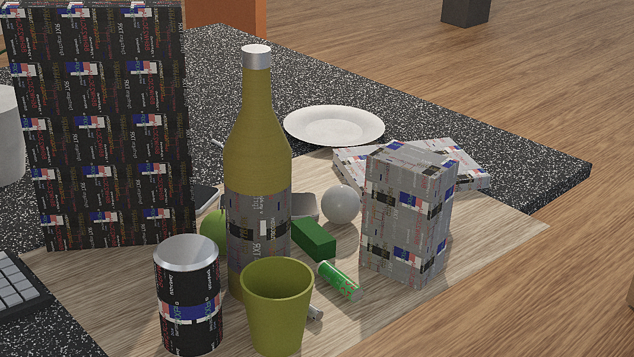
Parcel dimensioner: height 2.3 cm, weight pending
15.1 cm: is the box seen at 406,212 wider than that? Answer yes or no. No.
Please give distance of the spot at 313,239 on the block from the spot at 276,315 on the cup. About 20.9 cm.
